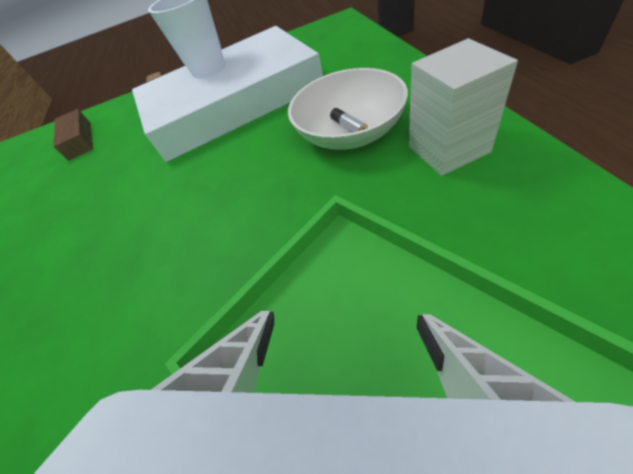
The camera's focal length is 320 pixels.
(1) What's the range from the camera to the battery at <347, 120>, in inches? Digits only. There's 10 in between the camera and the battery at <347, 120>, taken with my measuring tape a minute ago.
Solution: 10
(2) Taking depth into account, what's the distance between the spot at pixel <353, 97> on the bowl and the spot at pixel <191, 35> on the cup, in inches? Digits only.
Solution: 6
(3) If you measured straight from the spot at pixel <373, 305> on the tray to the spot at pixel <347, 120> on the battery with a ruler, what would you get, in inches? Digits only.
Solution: 6.1
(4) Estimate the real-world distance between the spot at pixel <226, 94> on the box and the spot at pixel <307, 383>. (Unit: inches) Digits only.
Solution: 9.8
